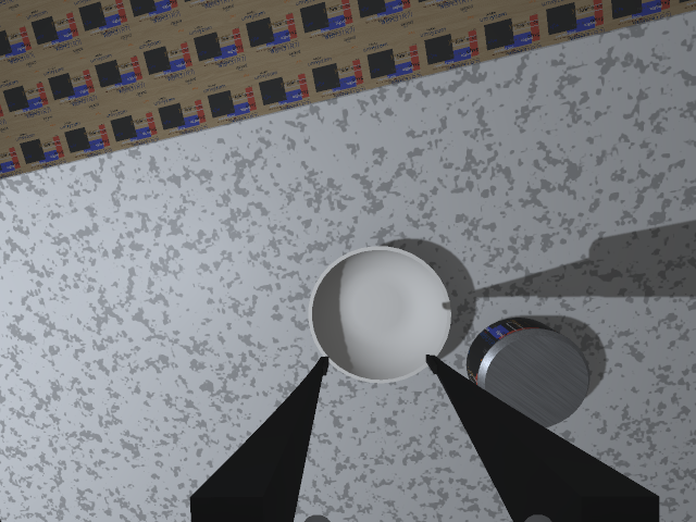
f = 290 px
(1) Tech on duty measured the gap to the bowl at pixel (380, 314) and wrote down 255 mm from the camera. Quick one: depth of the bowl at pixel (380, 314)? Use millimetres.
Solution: The z-distance from the camera to the bowl at pixel (380, 314) is 255 mm.
